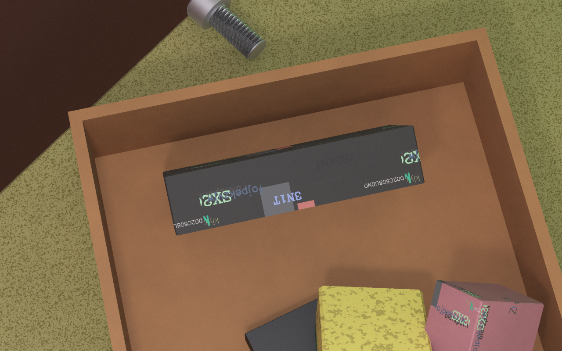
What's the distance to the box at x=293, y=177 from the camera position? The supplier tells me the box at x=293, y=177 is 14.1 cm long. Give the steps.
Real span ≈ 14.1 cm (from the question)
Opposite edges: (169, 203), (418, 151)
Span in pixels = √((418 − 169)² + (203 − 151)²) = 254 px
Focal length ≈ 1380 px
Depth = focal length × real span / span in pixels = 1380 × 14.1 / 254 = 76.6 cm
